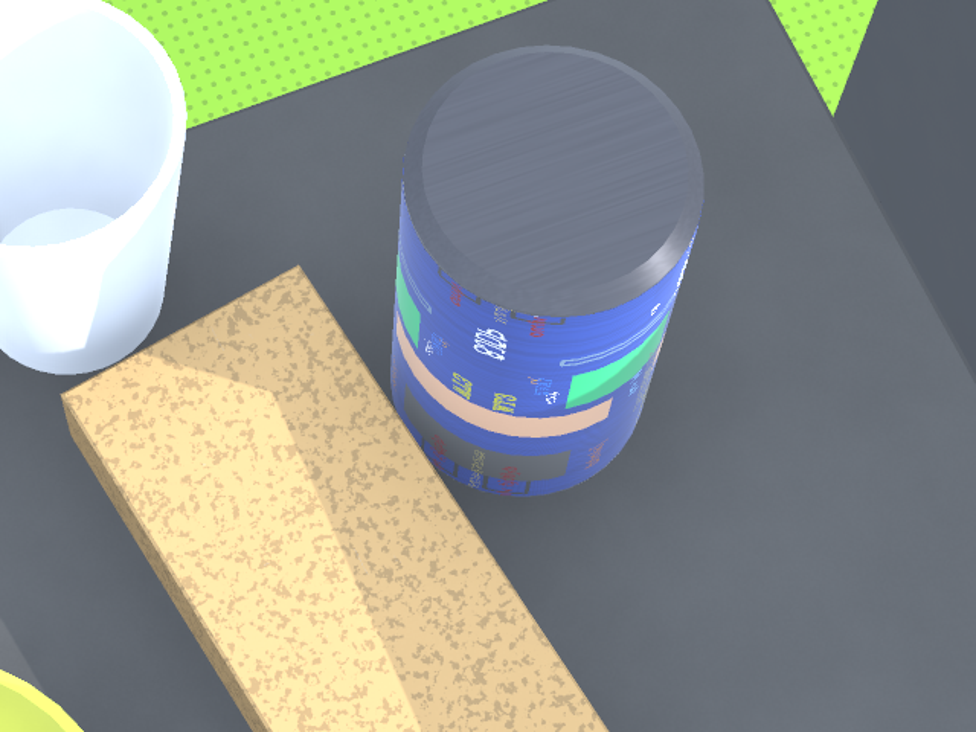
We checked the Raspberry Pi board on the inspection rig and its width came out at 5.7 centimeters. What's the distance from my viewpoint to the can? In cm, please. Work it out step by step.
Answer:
Physical span ≈ 6.5 cm
Endpoints: (397, 262), (680, 280)
Span in the image = √((680 - 397)² + (280 - 262)²) = 284 px
Focal length ≈ 2550 px
Distance = focal length · physical span / span in the image = 2550 · 6.5 / 284 = 58.4 cm
